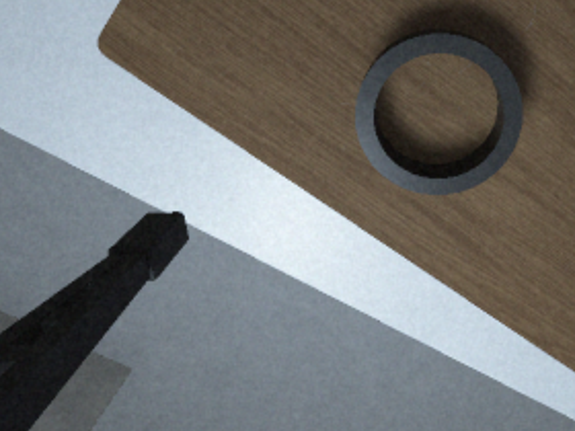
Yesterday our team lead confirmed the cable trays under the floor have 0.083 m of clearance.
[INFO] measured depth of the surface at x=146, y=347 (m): 1.702
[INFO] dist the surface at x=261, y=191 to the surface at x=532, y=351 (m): 0.231
